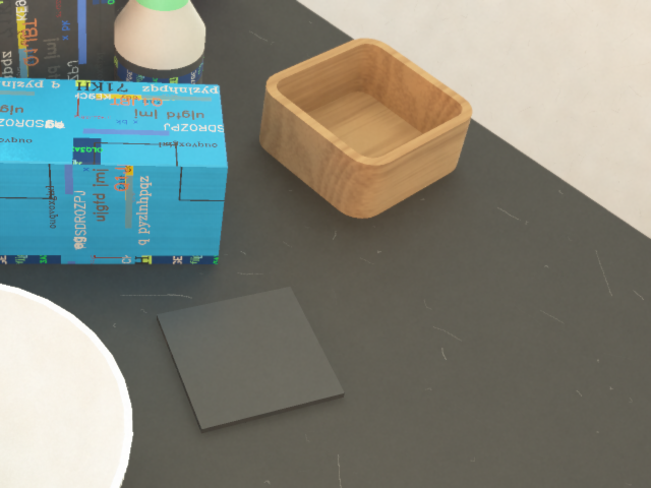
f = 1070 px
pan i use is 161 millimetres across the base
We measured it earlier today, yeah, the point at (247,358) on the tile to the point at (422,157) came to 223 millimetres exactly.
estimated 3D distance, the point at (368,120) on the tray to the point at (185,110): 214 millimetres
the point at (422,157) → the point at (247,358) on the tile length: 223 millimetres
